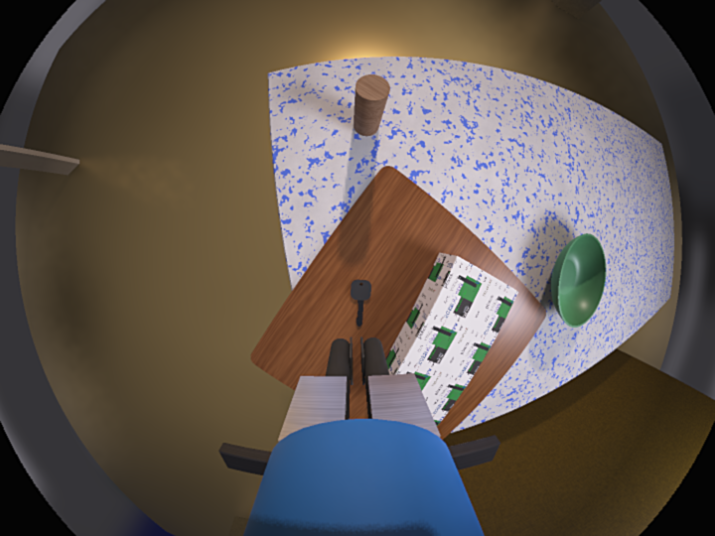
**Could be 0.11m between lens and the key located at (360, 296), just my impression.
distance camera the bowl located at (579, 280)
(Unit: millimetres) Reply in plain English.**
It's about 285 mm away.

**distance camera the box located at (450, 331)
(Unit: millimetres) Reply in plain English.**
Depth: 237 mm.

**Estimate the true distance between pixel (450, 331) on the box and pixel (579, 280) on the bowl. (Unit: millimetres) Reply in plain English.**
Around 283 mm, point to point.

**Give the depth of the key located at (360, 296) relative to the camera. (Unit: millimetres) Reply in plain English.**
About 276 mm from the camera.

